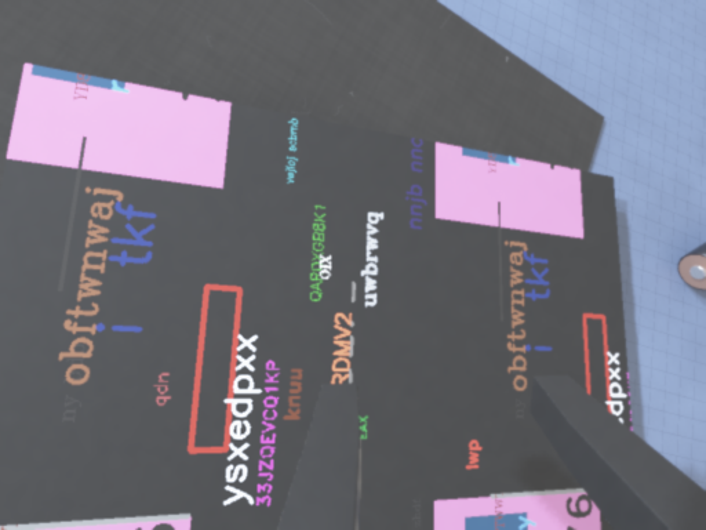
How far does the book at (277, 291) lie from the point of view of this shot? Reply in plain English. The z-distance from the camera to the book at (277, 291) is 163 mm.
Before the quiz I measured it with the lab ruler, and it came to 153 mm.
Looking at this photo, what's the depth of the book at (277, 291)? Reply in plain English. Relative to the camera, the book at (277, 291) sits at a depth of 153 mm.
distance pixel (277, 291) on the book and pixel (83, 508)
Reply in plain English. A straight line from pixel (277, 291) on the book to pixel (83, 508) would be 81 mm long.
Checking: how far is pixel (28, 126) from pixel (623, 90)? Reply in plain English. The direct distance between pixel (28, 126) and pixel (623, 90) works out to 266 mm.
